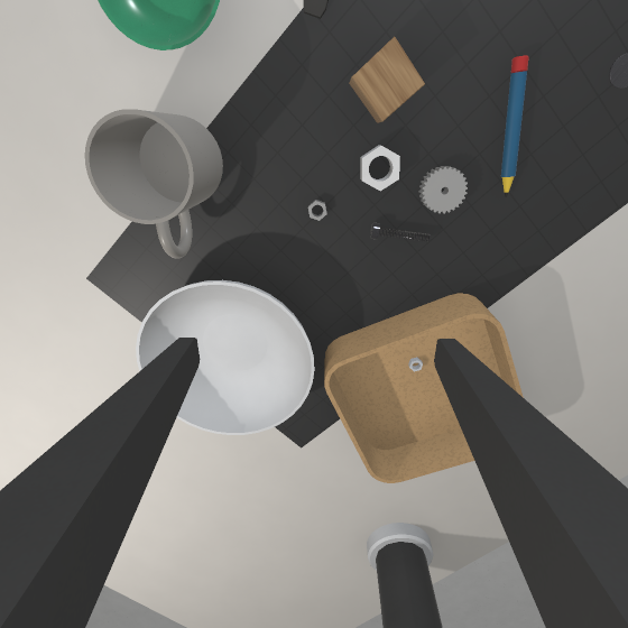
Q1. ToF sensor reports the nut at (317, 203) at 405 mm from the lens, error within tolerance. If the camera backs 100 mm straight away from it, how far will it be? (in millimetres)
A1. That would be 505 mm.

